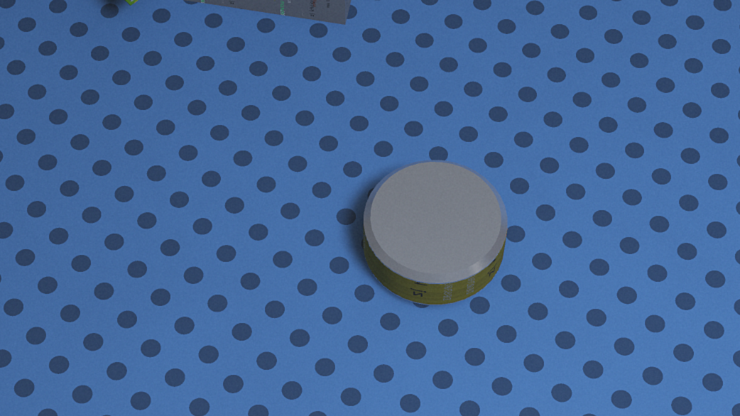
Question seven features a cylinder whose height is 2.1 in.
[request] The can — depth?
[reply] The scene depth at the can is 43.6 in.
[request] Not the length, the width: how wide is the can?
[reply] The can measures 3.3 in across.
